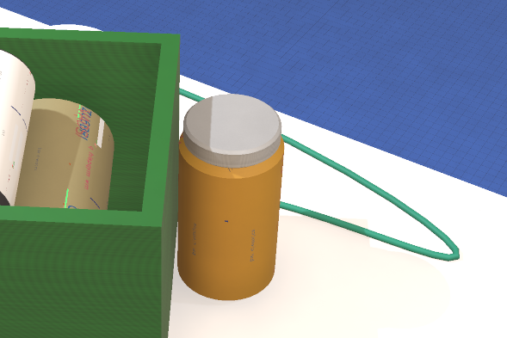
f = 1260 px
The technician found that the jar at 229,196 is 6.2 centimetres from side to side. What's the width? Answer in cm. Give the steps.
Real span ~ 6.2 cm (as stated)
Answer: 6.2 cm
